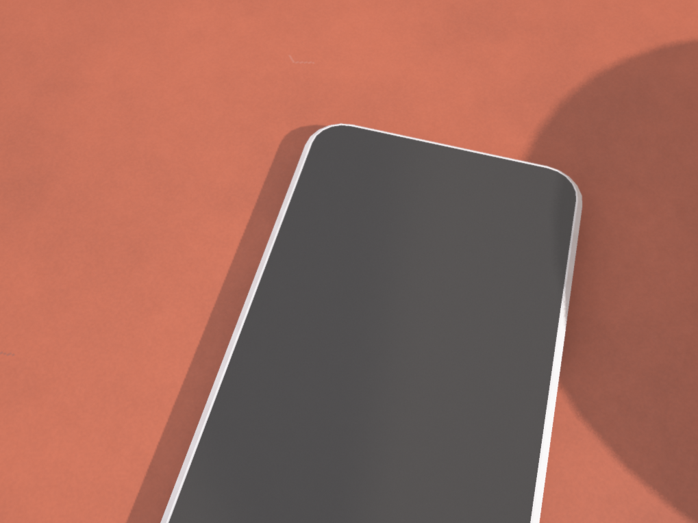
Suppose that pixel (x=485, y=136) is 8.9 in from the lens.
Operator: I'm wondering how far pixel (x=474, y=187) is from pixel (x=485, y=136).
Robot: About 1 in
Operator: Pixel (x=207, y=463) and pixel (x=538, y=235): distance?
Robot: About 3.7 in
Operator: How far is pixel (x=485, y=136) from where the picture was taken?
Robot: 8.9 in
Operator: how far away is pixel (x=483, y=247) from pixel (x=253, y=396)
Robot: About 2.6 in
